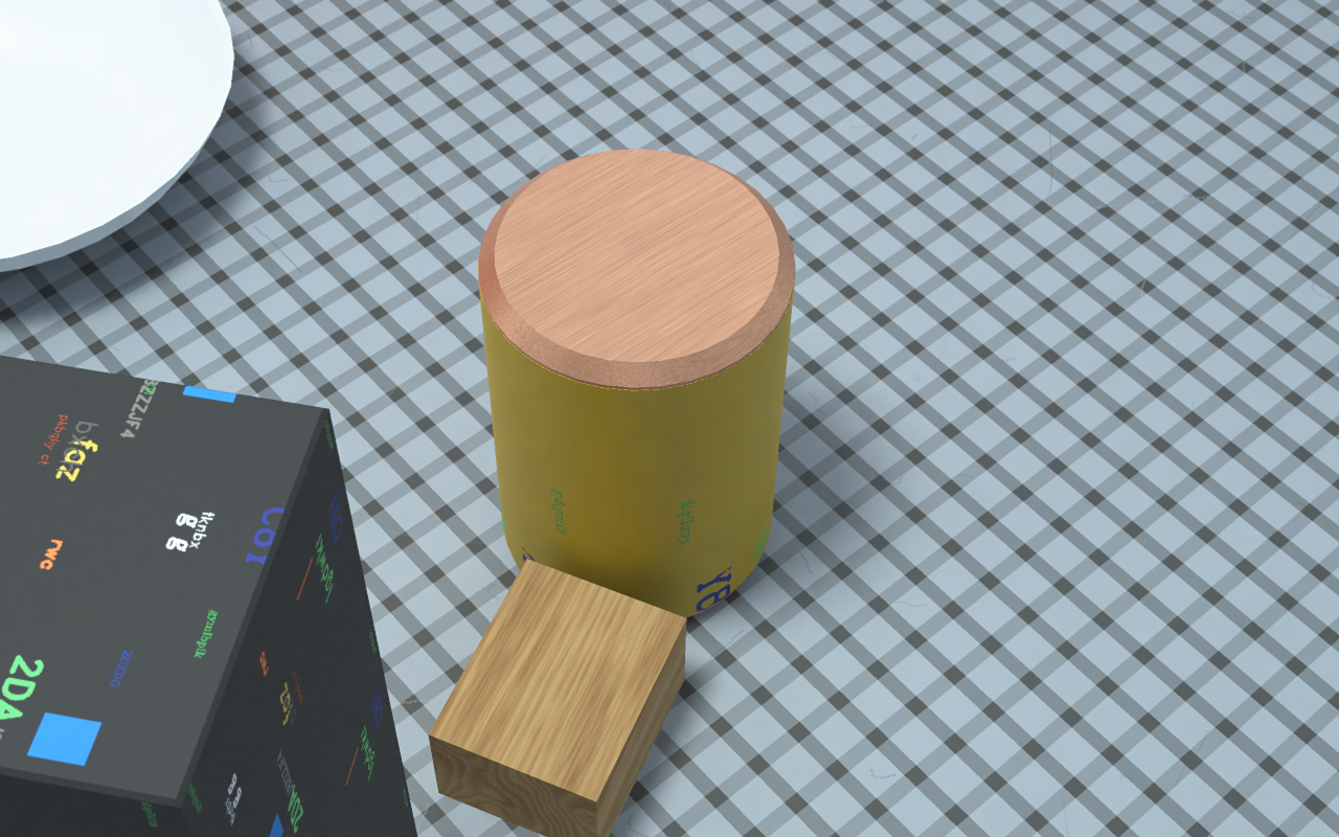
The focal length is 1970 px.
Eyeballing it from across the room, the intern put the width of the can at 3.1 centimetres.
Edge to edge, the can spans 7.1 centimetres.
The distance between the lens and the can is 43.7 centimetres.
